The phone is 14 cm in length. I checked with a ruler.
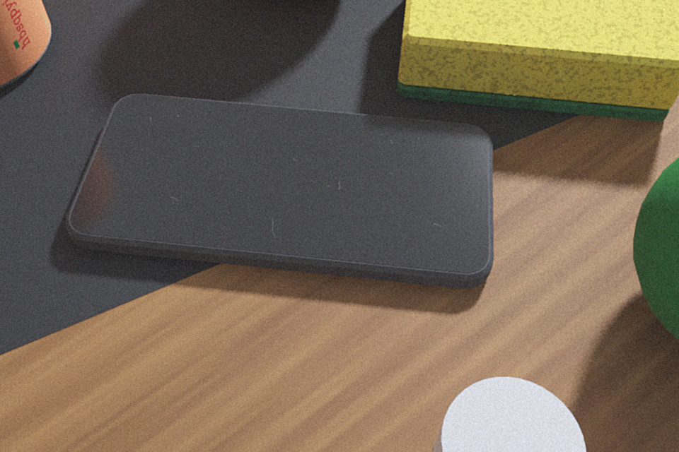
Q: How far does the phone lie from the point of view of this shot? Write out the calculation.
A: Real size = 14.0 cm (given)
Endpoints: (87, 166), (492, 209)
Apparent size = √((492 - 87)² + (209 - 166)²) = 407 px
Focal length ≈ 720 px
Depth = focal length · real size / apparent size = 720 · 14.0 / 407 = 24.8 cm
